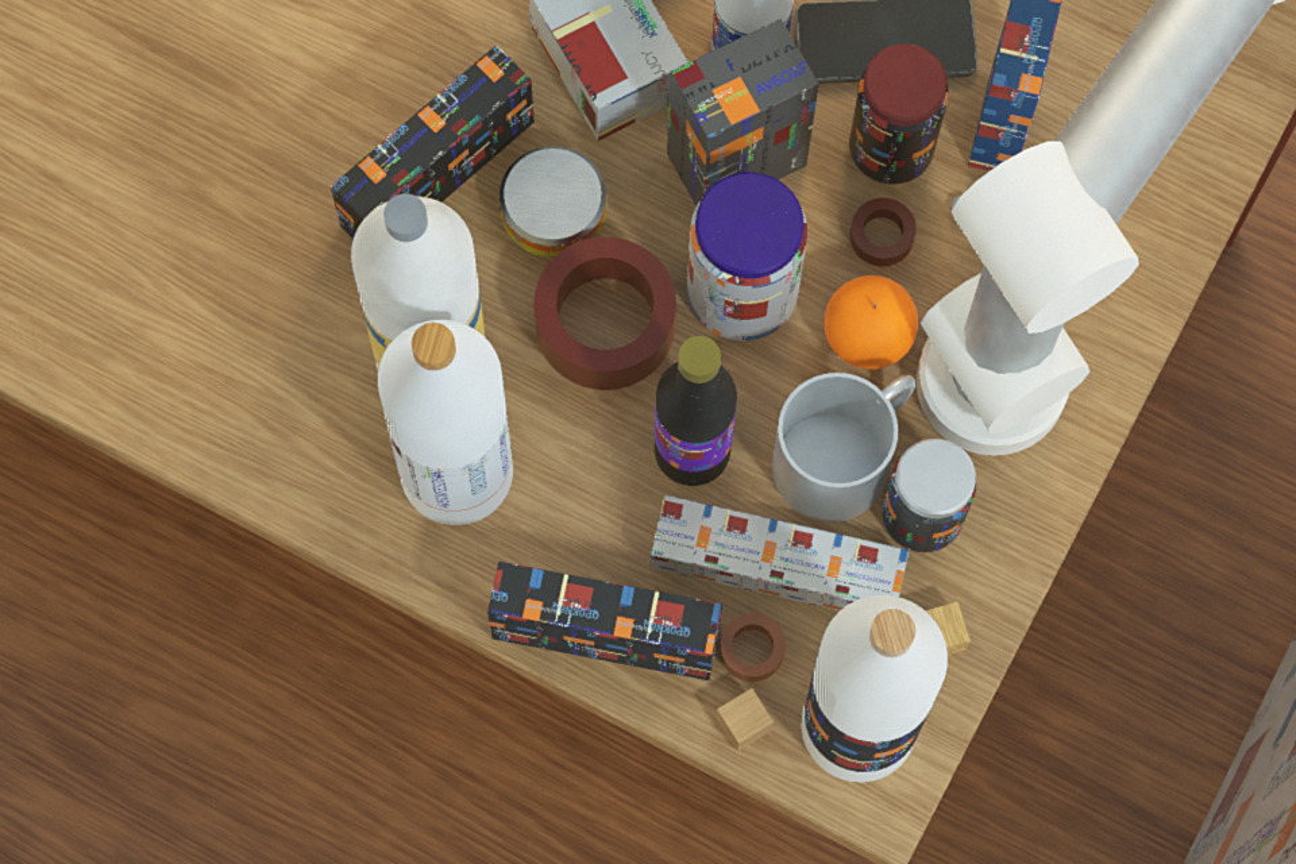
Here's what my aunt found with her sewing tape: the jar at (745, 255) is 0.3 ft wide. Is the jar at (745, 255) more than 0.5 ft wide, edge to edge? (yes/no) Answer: No
